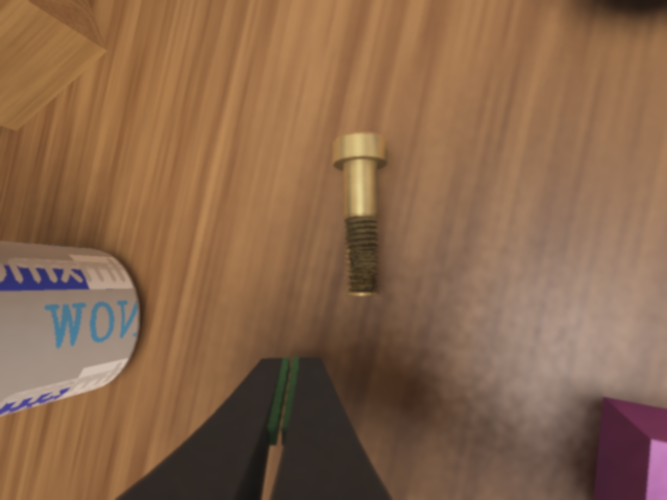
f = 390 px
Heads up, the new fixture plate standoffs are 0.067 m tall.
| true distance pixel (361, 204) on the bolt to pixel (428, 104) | 0.038 m. |
